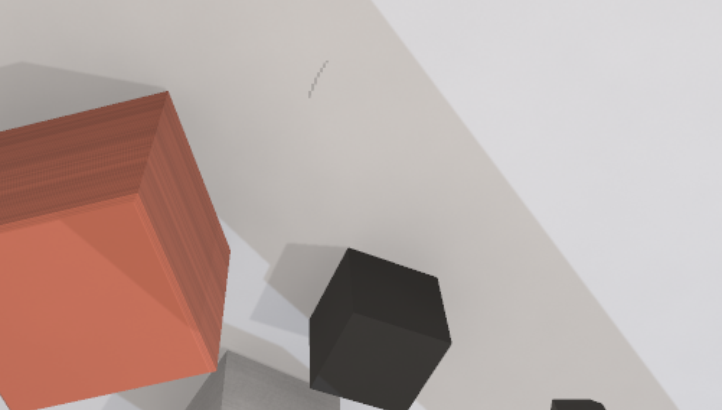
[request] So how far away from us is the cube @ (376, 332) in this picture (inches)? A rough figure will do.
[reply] Depth: 9 inches.
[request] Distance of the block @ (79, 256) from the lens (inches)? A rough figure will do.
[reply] 7 inches, roughly.
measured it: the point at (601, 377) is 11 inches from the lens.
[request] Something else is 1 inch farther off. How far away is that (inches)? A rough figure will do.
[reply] It works out to 12 inches.
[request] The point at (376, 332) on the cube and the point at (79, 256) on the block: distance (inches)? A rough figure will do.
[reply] I get 3 inches.
